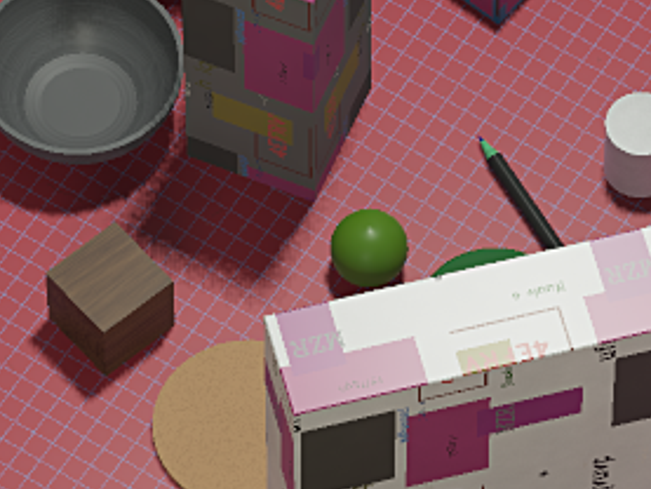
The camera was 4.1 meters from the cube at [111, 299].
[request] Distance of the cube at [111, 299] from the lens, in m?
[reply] 4.1 metres
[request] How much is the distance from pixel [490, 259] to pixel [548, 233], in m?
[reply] 0.13 metres
